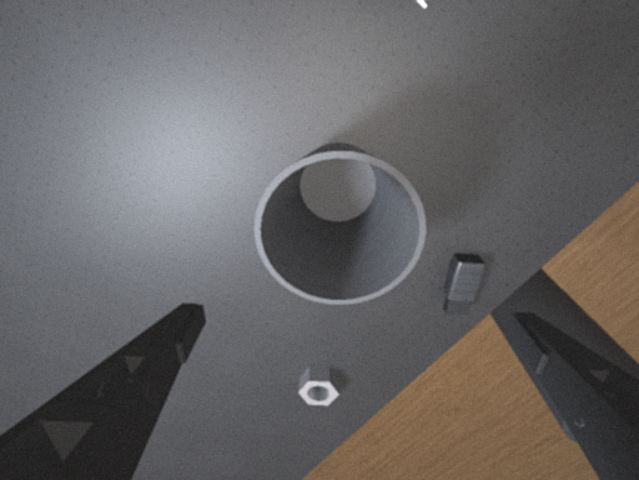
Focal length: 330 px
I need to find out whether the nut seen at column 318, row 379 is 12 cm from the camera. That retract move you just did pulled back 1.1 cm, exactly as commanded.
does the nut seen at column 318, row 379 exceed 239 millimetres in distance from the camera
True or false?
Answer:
true
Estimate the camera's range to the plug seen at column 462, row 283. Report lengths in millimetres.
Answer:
236
